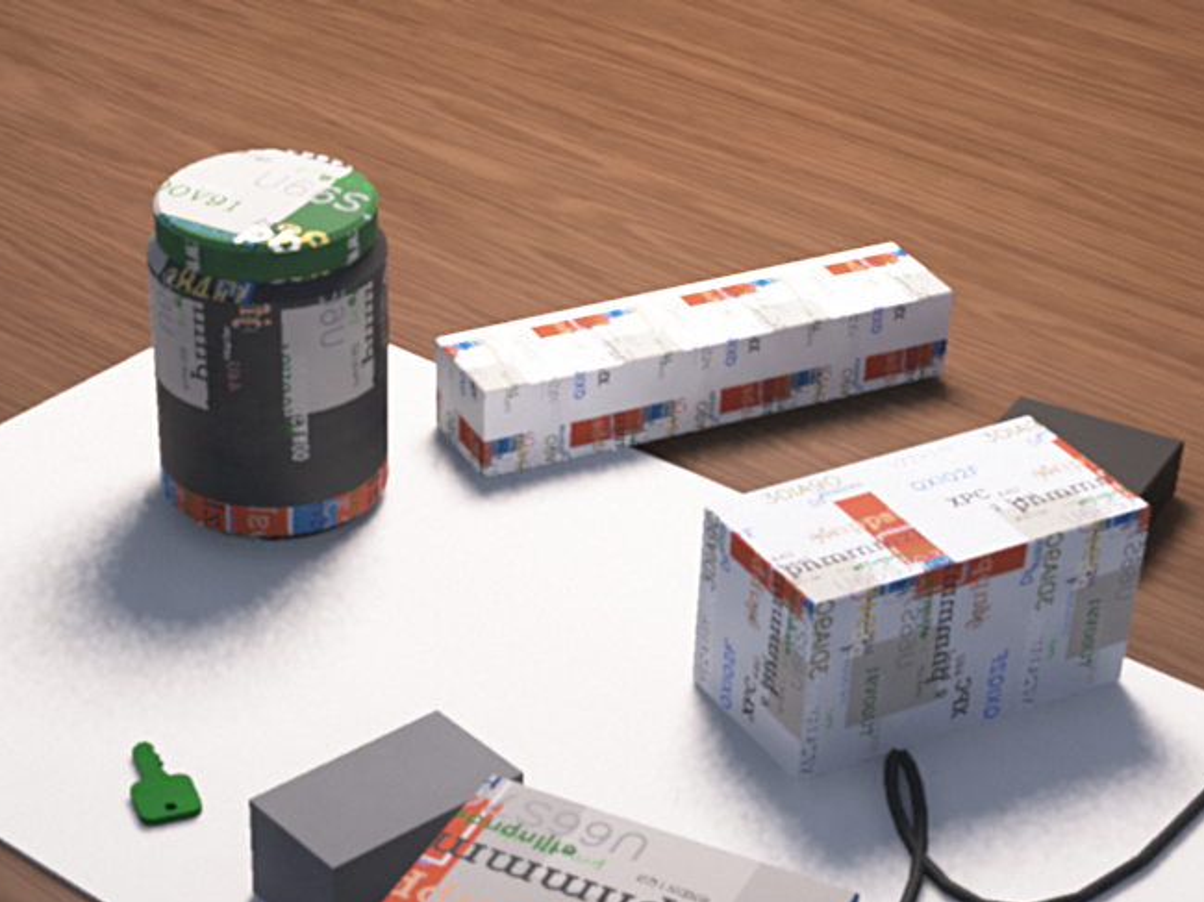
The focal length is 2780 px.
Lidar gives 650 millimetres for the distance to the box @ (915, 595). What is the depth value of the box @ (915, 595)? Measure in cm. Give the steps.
Depth ≈ 65.0 cm (your figure)
No estimate is needed, so the answer is 65.0 cm.
